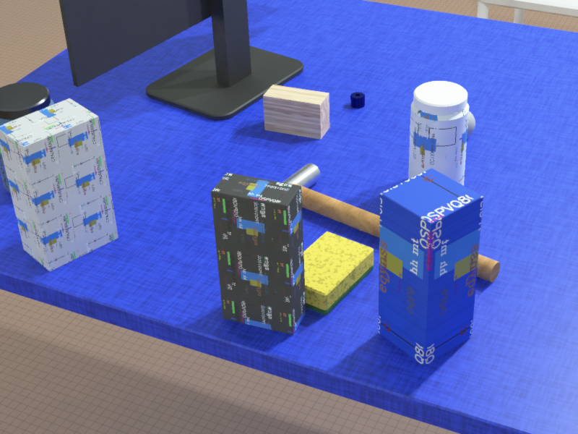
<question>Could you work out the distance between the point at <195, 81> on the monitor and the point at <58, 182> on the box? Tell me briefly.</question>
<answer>It's about 47.4 cm.</answer>
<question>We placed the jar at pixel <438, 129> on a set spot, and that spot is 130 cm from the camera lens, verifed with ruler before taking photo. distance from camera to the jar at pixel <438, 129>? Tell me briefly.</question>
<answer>No need to estimate: it's 130 cm.</answer>
